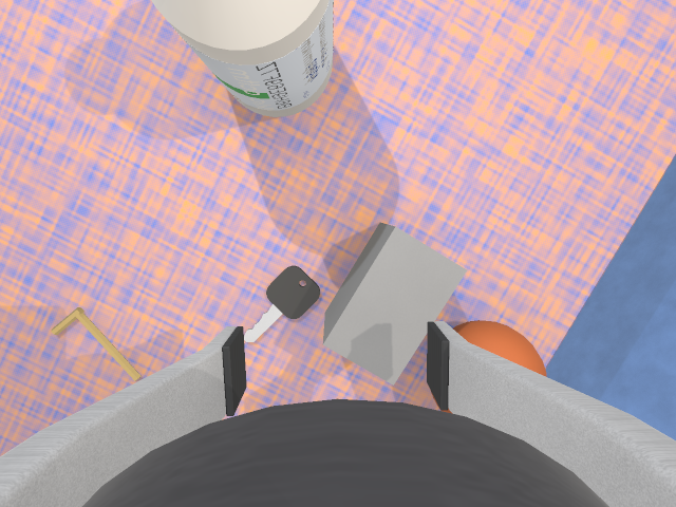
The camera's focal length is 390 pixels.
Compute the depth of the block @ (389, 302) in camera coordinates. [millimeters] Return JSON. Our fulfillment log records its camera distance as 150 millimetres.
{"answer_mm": 150}

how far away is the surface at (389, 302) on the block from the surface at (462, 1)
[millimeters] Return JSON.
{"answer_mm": 145}

